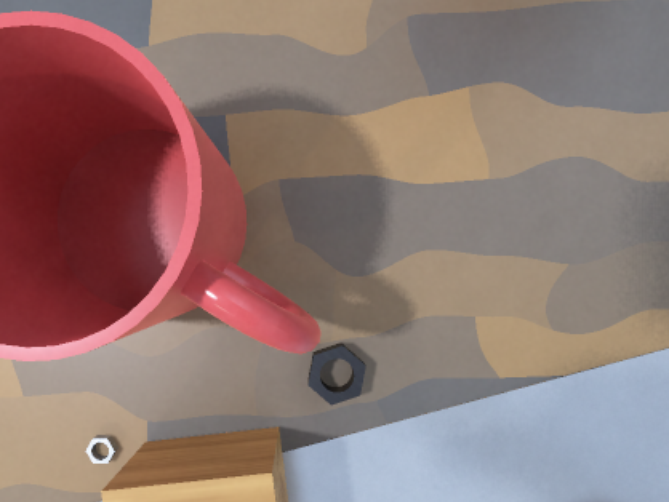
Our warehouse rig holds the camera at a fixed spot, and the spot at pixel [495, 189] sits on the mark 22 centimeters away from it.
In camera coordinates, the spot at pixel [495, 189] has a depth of 22 centimeters.
